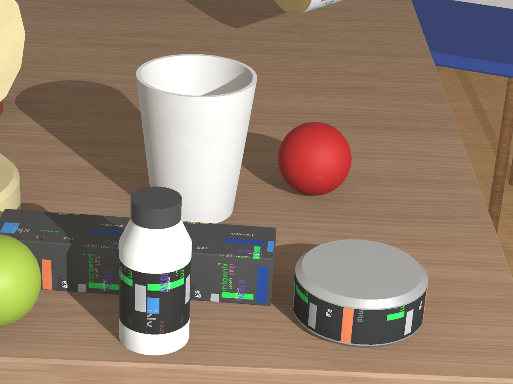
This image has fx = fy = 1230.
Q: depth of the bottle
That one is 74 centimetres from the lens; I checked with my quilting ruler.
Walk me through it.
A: Distance from the camera = 74.0 cm, as given
There's nothing to calculate: the depth is 74.0 cm.
